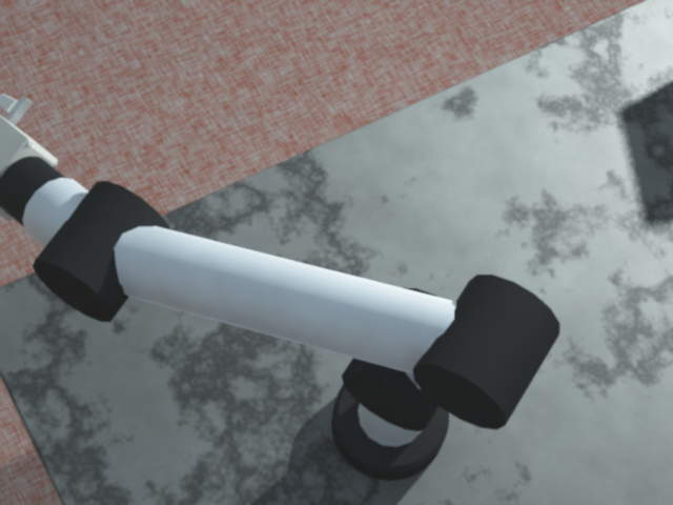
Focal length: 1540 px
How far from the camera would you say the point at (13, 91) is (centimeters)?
252.1cm
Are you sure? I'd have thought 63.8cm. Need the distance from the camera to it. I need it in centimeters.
252.1cm
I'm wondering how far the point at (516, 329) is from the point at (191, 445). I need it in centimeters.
37.8cm
